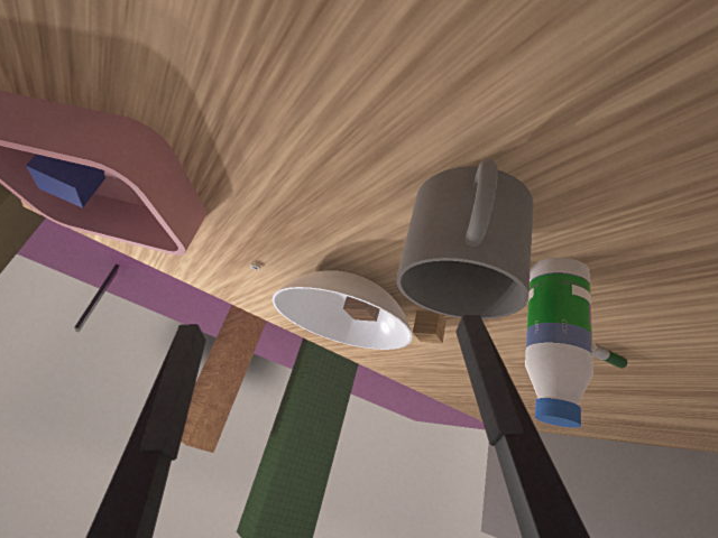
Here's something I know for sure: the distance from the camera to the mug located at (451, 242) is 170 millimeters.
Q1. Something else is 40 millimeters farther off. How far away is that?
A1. 210 millimeters

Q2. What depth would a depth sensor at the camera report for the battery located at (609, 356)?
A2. ~326 millimeters

